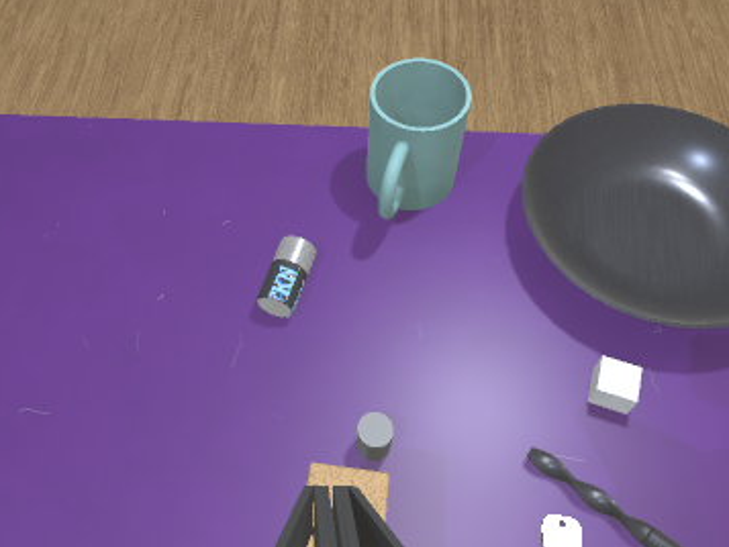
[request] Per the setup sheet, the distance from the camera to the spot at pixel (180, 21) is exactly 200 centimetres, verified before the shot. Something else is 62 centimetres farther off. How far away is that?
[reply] 262 centimetres
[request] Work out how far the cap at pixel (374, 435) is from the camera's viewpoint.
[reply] 45.1 centimetres
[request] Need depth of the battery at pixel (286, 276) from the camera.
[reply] 50.3 centimetres
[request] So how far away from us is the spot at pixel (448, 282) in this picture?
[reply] 53.5 centimetres
